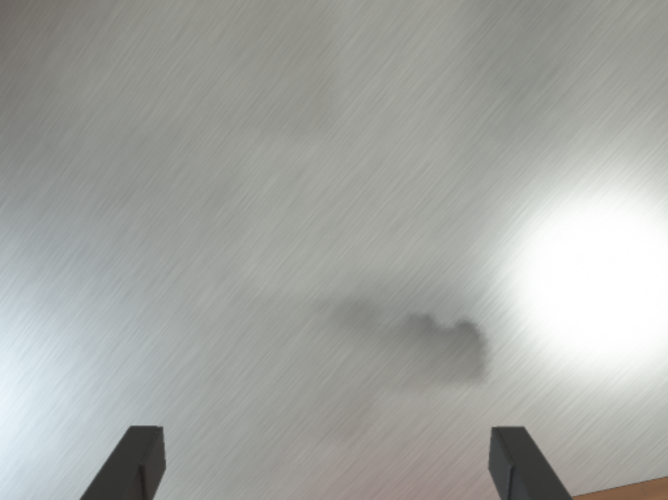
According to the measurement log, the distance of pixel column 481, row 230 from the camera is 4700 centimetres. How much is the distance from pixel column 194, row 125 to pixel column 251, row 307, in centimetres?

8.3 centimetres

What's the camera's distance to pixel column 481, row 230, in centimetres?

I think there's been a mix-up: it looks like 24.8 centimetres, not 4700 centimetres.

